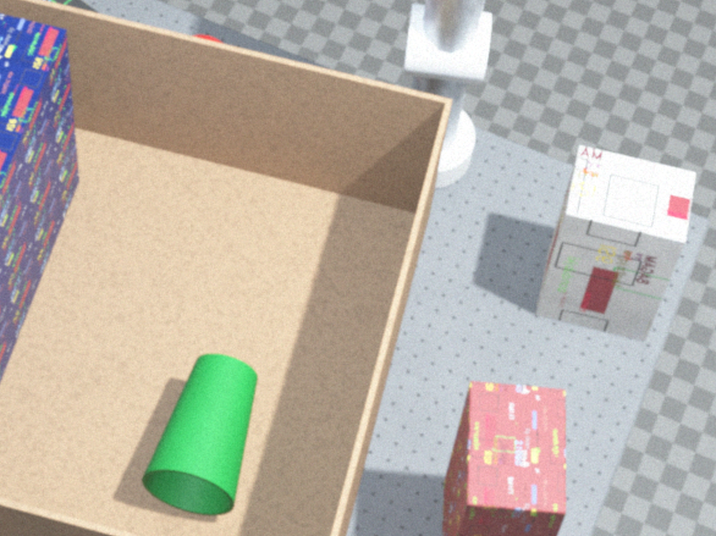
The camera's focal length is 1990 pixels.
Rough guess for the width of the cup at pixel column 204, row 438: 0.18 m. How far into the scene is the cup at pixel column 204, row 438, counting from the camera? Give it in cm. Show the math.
Actual size ≈ 5.9 cm
Endpoints: (170, 416), (243, 450)
Apparent size = √((243 − 170)² + (450 − 416)²) = 81 px
Depth = focal length × actual size / apparent size = 1990 × 5.9 / 81 = 145.0 cm
